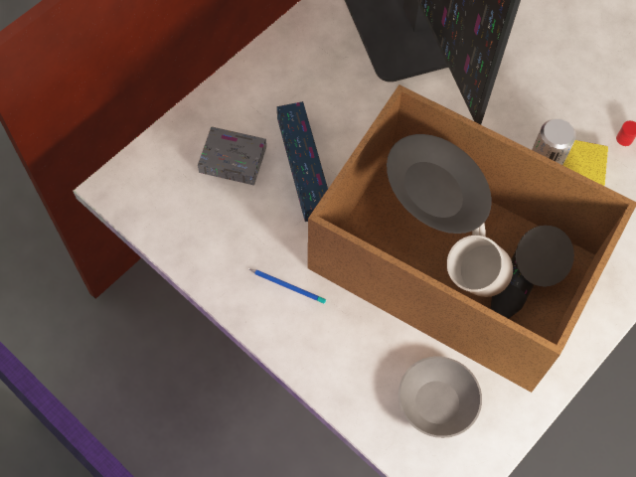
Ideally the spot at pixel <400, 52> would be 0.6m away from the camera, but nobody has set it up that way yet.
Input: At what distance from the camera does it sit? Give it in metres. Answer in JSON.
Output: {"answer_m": 1.6}
